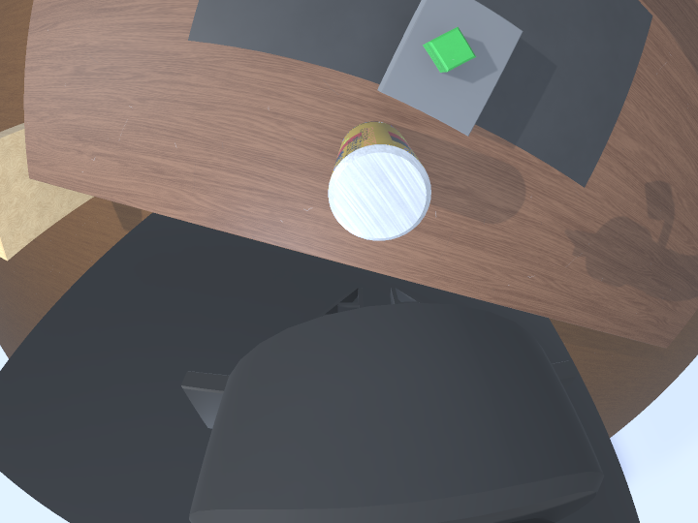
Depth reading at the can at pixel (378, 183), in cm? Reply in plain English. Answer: Seen from the camera, the can at pixel (378, 183) lies at a depth of 18.8cm.
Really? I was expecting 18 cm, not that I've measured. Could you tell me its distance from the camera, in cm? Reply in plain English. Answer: Seen from the camera, the can at pixel (378, 183) lies at a depth of 18.8cm.
